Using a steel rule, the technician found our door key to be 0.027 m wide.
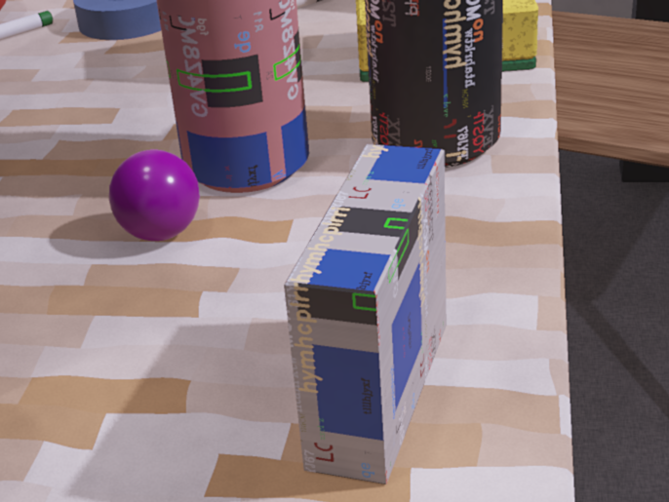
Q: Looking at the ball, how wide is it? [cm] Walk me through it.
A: Depth ≈ 49.7 cm
Edges: (111, 181), (196, 209)
Span in pixels = √((196 − 111)² + (209 − 181)²) = 89 px
Focal length ≈ 1160 px
Actual span = depth × span in pixels / focal length = 49.7 × 89 / 1160 = 3.8 cm
